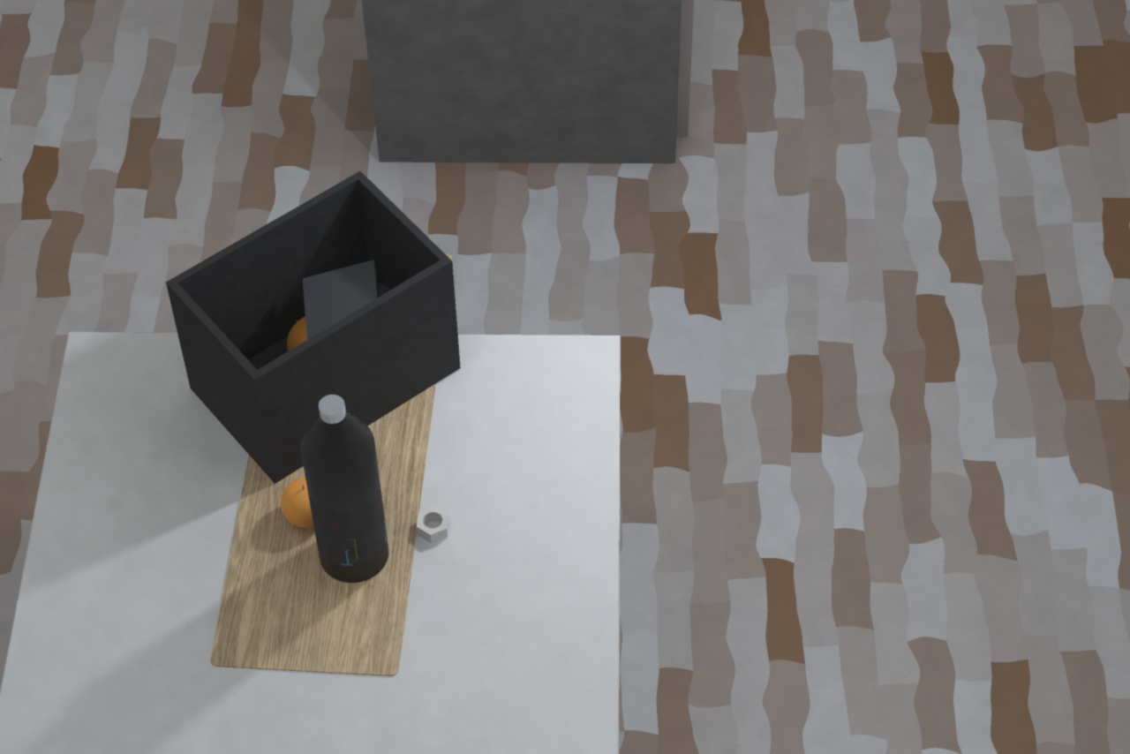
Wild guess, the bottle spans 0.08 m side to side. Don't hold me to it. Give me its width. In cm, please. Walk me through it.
Depth ≈ 274.6 cm
Endpoints: (308, 494), (380, 482)
Apparent span = √((380 - 308)² + (494 - 482)²) = 73 px
Focal length ≈ 2300 px
Real span = depth × apparent span / focal length = 274.6 × 73 / 2300 = 8.7 cm
